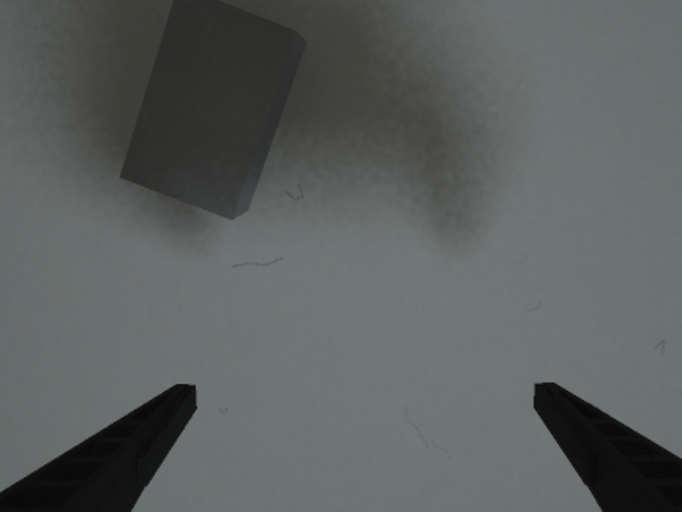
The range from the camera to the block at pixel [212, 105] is 176mm.
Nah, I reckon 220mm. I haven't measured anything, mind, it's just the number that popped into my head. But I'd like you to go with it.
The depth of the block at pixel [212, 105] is 176mm.
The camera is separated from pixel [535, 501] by 222mm.
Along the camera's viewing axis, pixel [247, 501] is 231mm out.
